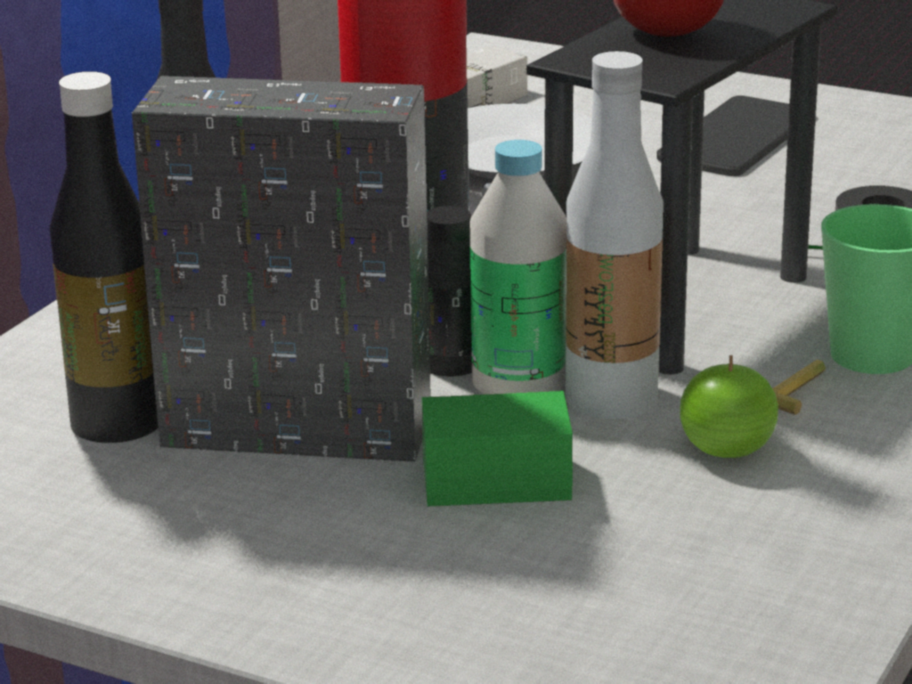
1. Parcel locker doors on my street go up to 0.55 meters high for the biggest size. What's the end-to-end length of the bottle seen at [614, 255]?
around 0.24 meters
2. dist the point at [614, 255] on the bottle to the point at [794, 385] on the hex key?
0.17 meters or so.
